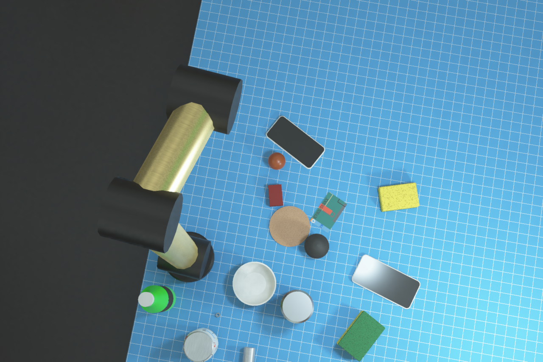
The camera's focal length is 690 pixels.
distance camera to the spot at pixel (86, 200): 91 in
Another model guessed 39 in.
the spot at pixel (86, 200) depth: 91 in
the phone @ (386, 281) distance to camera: 64 in
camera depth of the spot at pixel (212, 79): 42 in
